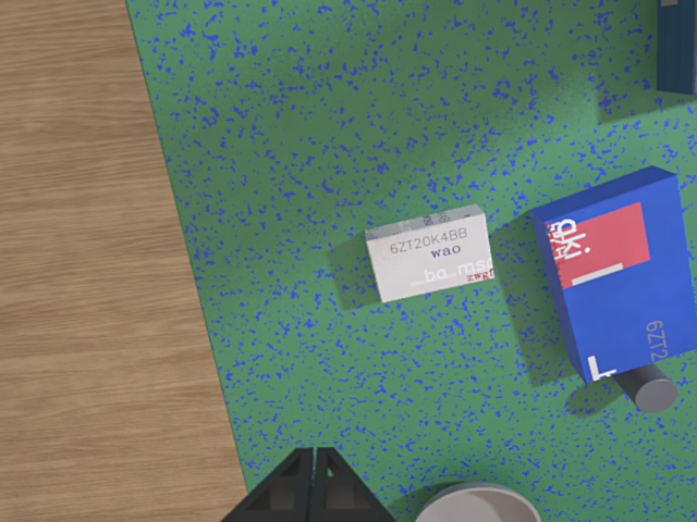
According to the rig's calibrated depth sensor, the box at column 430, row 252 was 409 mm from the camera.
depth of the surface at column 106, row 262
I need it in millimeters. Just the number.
1406
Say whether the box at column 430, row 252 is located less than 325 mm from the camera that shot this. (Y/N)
N
